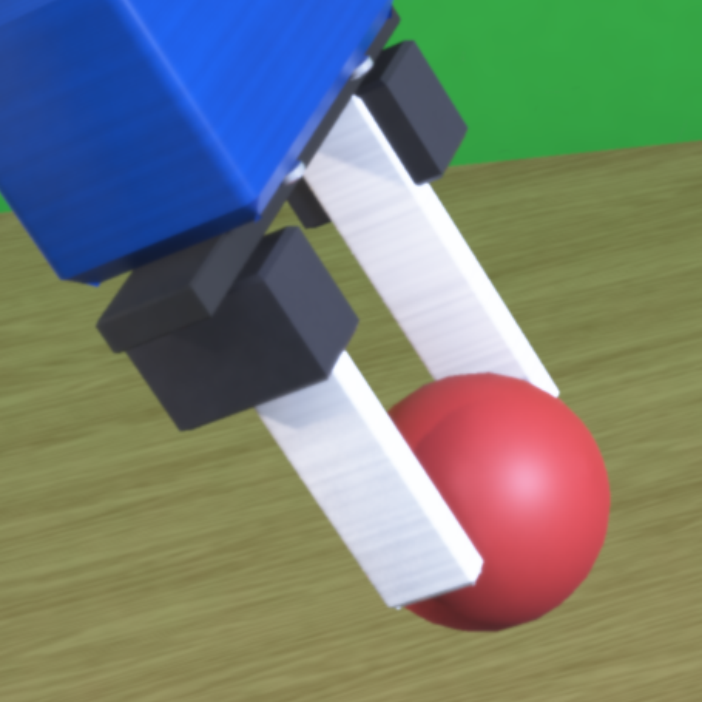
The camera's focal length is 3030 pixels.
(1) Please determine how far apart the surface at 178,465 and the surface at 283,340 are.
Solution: 87.7 inches
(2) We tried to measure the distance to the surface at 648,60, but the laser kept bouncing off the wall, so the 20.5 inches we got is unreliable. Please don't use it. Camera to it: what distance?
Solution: 123.7 inches
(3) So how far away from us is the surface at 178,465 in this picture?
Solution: 105 inches
